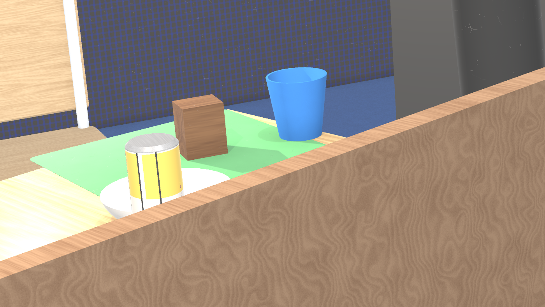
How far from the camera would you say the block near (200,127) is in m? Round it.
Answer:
1.8 m
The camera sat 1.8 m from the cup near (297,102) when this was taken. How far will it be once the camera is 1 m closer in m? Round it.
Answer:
0.8 m
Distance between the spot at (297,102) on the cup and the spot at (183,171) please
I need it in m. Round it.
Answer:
0.2 m
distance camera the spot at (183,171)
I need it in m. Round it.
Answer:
1.6 m
